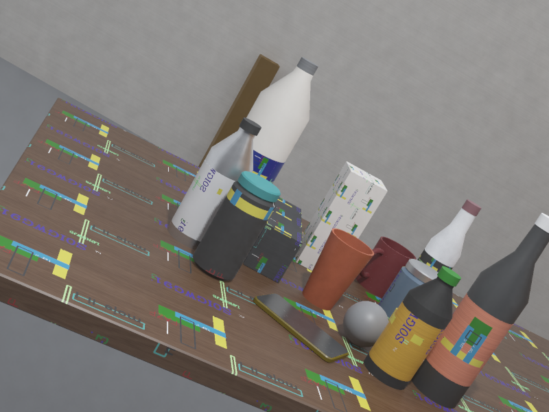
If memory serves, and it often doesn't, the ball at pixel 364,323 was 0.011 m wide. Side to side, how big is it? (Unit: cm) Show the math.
Distance from the camera: about 113.8 cm
Opposite edges: (346, 311), (380, 333)
Apparent size = sqrt((380 - 346)^2 + (333 - 311)^2) = 40 px
Focal length: about 790 px
True size = distance from the camera * apparent size / focal length = 113.8 * 40 / 790 = 5.8 cm
